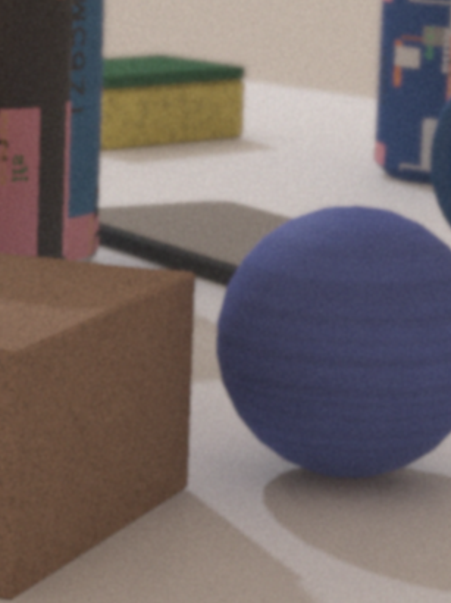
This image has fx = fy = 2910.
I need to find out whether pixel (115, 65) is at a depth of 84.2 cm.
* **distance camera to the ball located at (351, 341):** 68.2 cm
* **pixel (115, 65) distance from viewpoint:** 129.9 cm
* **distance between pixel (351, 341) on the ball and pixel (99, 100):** 31.2 cm
